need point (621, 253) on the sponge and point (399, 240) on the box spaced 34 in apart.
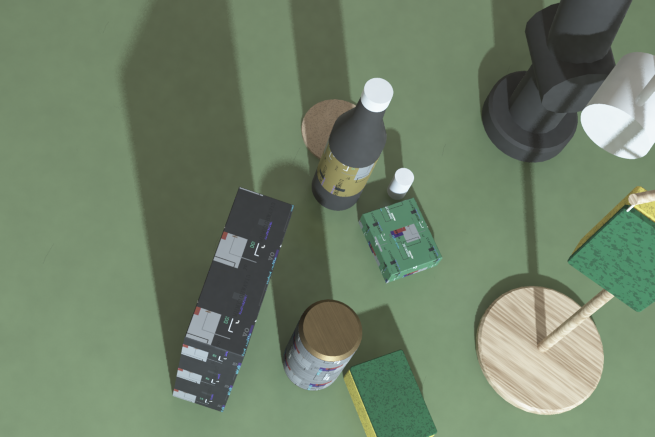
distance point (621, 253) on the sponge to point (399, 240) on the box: 19 in
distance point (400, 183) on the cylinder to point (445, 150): 4 in
